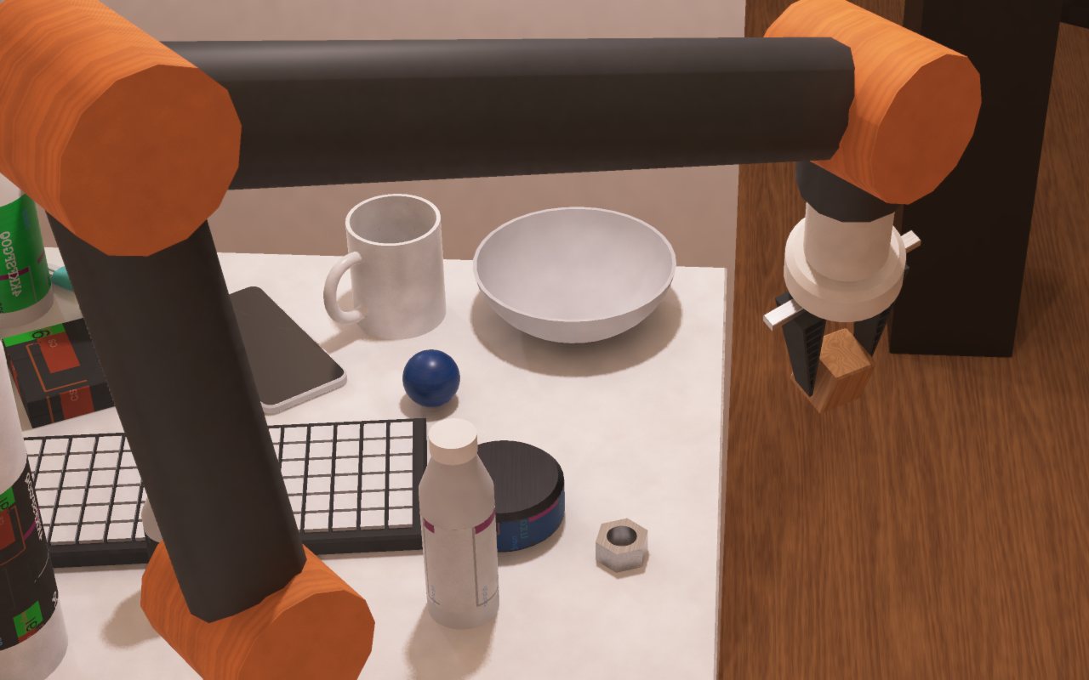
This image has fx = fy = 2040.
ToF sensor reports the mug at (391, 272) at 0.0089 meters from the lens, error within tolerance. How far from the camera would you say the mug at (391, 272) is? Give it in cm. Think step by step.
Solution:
0.0089 meters can't be right, so I'll go by the picture.
Physical span ≈ 8.9 cm
Endpoints: (330, 270), (442, 263)
Span in the image = √((442 - 330)² + (270 - 263)²) = 112 px
Distance = focal length × physical span / span in the image = 2040 × 8.9 / 112 = 162.1 cm
